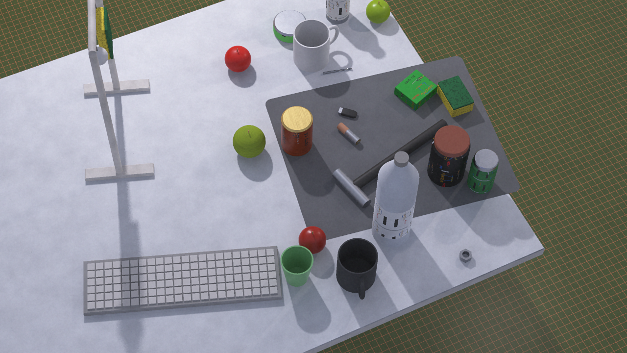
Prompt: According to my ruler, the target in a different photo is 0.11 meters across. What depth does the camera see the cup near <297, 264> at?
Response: I'd say 2.66 meters.

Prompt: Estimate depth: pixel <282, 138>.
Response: I'd say 2.8 meters.

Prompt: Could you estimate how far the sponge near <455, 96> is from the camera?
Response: About 2.88 meters.

